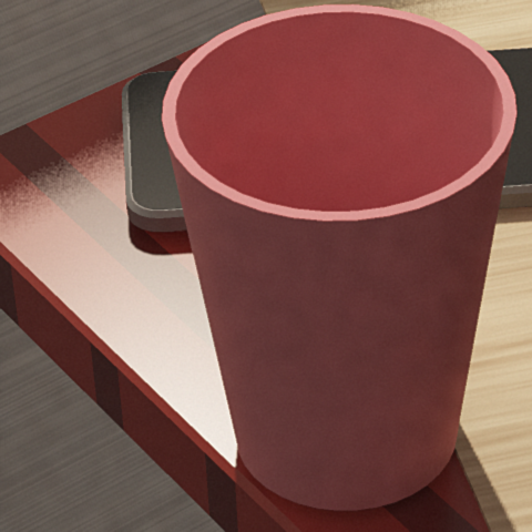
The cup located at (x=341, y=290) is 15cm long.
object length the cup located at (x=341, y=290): 15cm
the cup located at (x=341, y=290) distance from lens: 70.3cm
